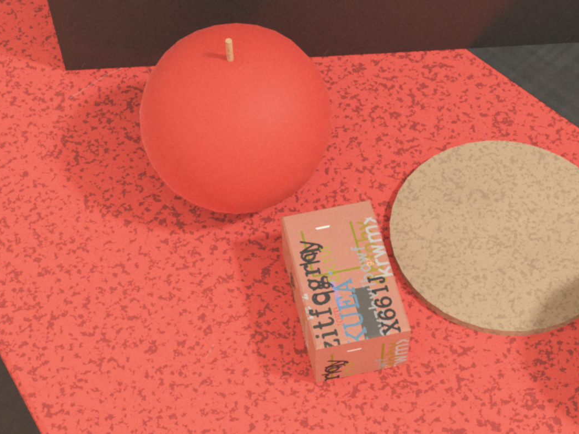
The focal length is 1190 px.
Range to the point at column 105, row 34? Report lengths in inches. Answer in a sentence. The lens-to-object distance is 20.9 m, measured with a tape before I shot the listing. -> About 20.9 in, going by the photo. Is 20.9 m a typo?
